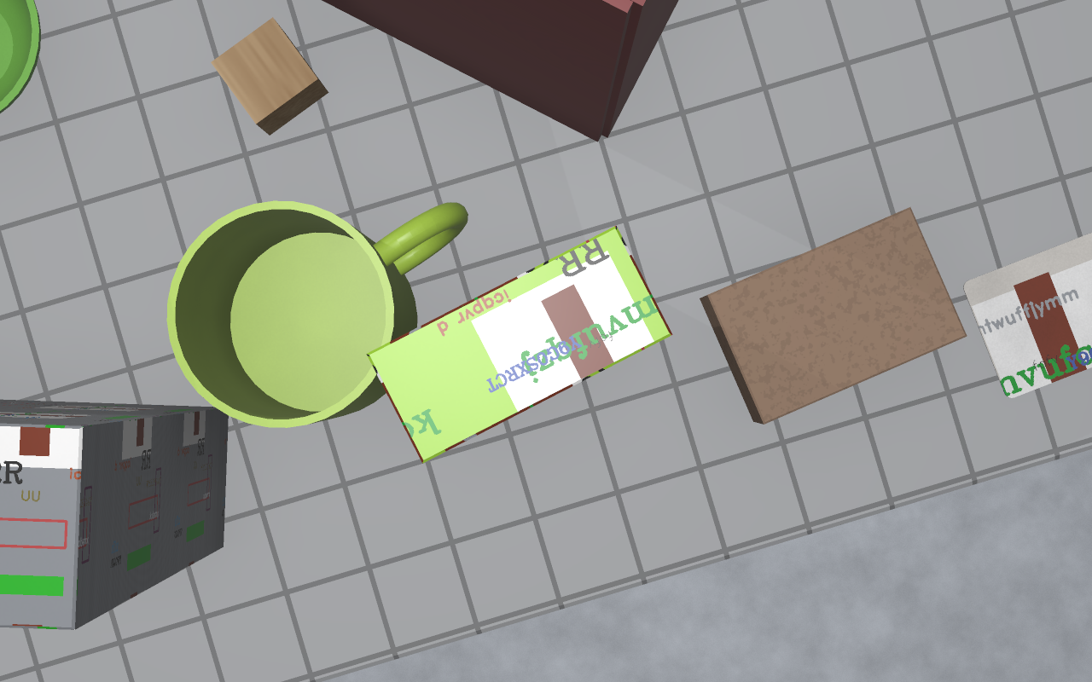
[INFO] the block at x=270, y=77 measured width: 3 centimeters
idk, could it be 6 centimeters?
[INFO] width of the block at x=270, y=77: 3 centimeters
